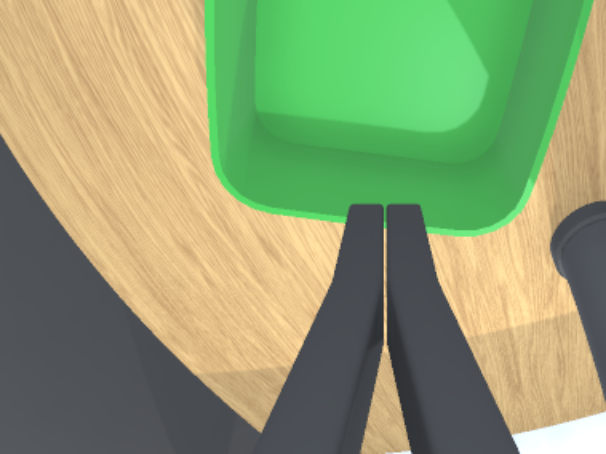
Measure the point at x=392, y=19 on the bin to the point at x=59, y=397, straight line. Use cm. 57.4 cm
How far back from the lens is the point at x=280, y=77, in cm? 31.7 cm
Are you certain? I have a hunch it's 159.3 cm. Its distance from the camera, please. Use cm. 31.7 cm
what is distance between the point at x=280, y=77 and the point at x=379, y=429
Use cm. 55.8 cm
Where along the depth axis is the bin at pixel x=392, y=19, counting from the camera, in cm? 27.5 cm
